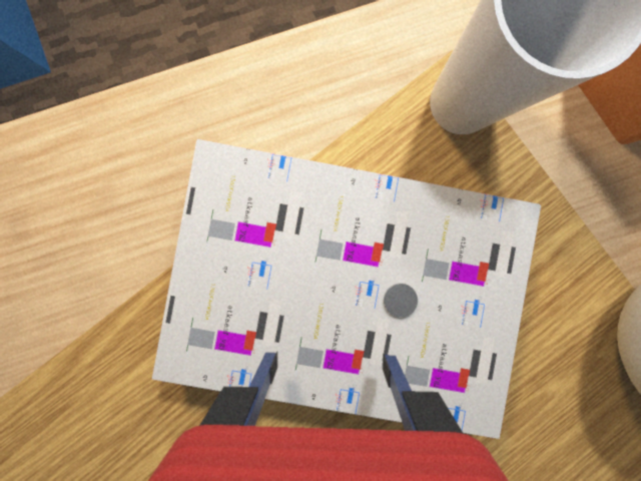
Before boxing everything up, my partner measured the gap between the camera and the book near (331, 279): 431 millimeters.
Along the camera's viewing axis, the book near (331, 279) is 431 millimeters out.
